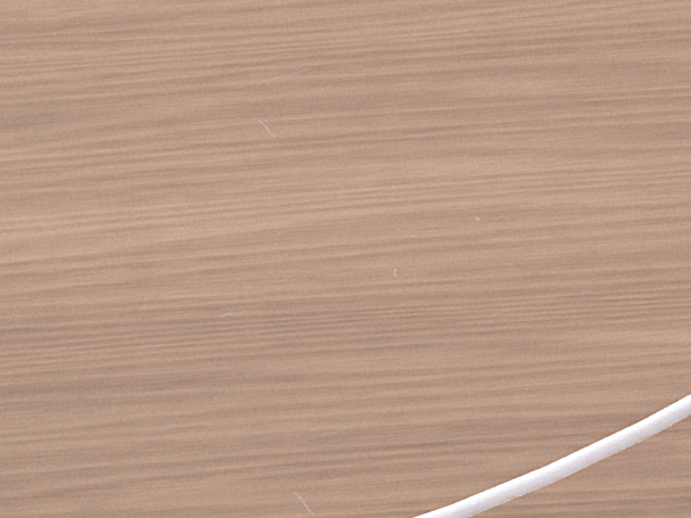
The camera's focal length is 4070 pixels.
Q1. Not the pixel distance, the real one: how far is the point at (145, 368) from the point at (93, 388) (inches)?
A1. 0.7 inches

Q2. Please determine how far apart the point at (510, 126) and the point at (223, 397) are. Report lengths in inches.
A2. 6.3 inches

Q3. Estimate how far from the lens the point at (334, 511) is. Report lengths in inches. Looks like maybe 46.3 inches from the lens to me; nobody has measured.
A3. 43.1 inches

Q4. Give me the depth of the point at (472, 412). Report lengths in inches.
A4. 44.5 inches

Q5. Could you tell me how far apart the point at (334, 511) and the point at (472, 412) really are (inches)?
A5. 2.3 inches

